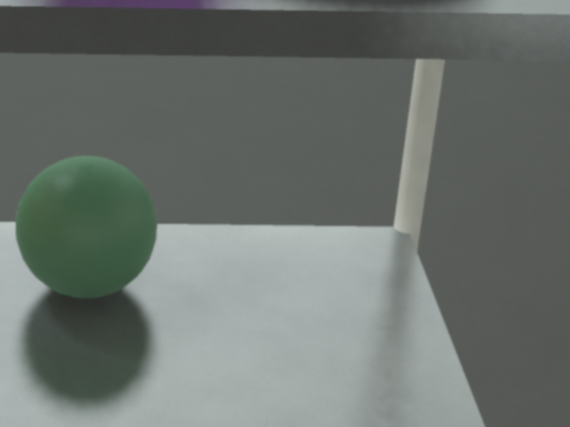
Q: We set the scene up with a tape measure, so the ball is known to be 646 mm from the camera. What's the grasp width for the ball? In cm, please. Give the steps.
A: Distance = 64.6 cm (your figure)
Edge pixels: (15, 227), (156, 227)
Size in the image = 156 - 15 = 141 px
Focal length: about 1230 px
Physical size = distance * size in the image / focal length = 64.6 * 141 / 1230 = 7.4 cm
